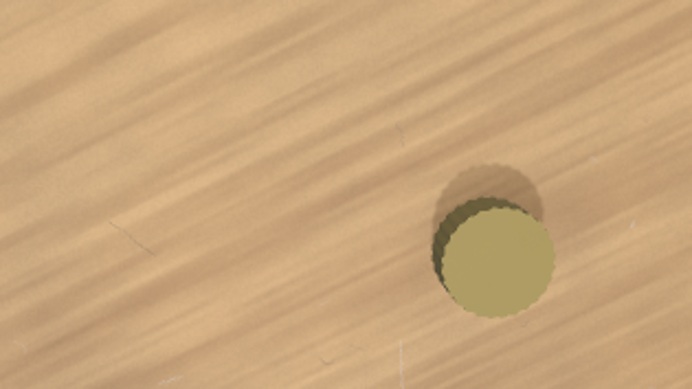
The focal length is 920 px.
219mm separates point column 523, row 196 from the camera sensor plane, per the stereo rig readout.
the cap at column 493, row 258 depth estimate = 209mm
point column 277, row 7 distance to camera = 204mm
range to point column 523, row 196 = 219mm
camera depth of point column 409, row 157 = 214mm
